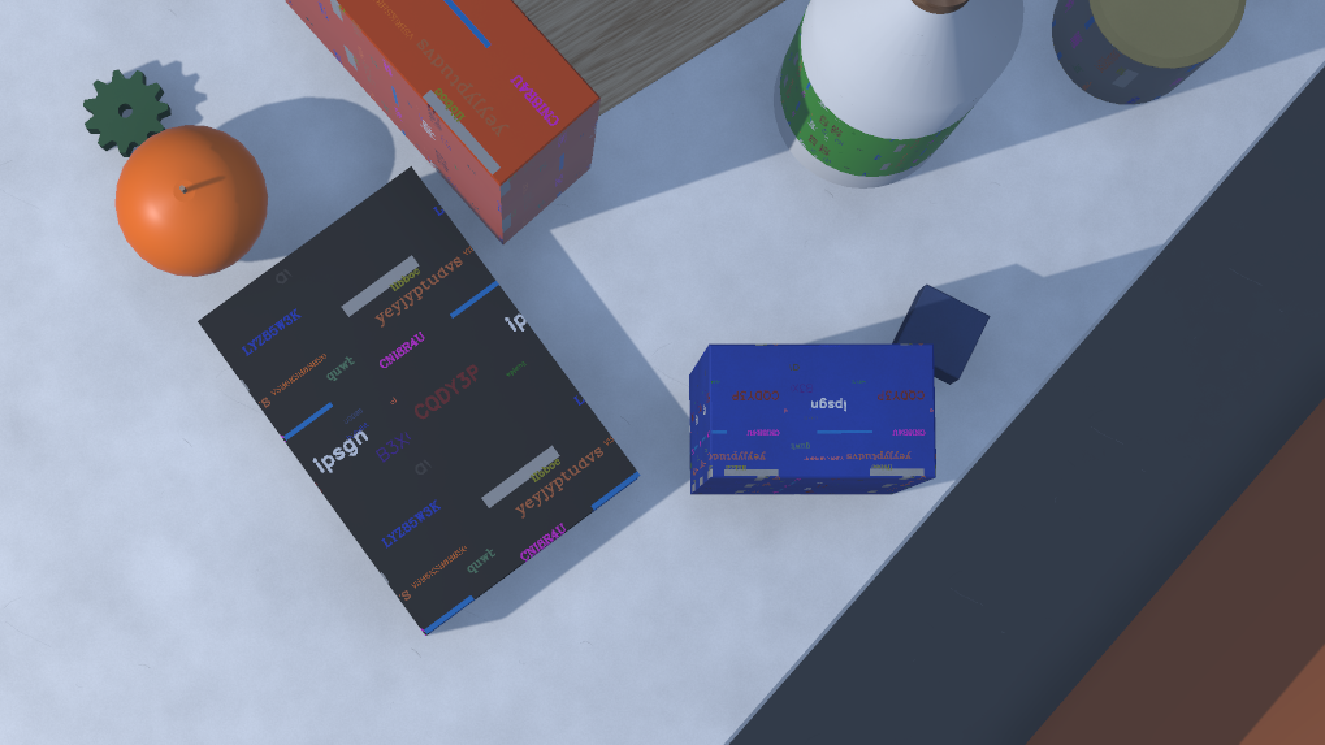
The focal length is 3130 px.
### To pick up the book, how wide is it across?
0.13 metres.

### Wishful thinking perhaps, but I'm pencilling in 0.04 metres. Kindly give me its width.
0.13 metres.

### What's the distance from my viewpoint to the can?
1.45 metres.

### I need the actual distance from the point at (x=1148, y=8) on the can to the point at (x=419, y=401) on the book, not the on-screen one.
0.39 metres.

